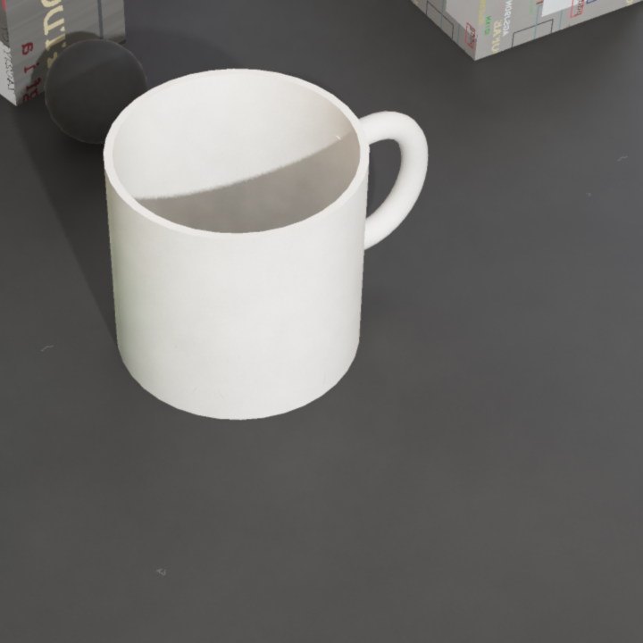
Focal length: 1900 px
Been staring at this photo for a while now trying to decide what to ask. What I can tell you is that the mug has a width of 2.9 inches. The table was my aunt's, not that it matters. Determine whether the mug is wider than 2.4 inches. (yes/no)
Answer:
yes
